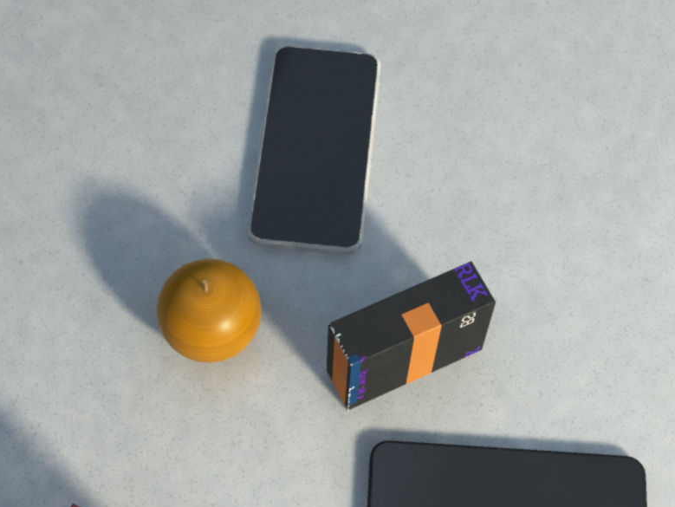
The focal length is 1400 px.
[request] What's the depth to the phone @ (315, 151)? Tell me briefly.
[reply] The camera sees the phone @ (315, 151) at a depth of 87.6 cm.
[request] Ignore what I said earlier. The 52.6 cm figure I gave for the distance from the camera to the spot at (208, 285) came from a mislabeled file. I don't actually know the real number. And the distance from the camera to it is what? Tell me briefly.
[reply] The camera is separated from the spot at (208, 285) by 78 cm.
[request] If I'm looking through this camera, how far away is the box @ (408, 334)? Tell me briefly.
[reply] Relative to the camera, the box @ (408, 334) sits at a depth of 75.5 cm.
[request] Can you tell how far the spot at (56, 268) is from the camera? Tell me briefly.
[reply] The range from the camera to the spot at (56, 268) is 84.4 cm.
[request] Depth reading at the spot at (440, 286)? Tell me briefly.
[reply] Along the camera's viewing axis, the spot at (440, 286) is 76.9 cm out.
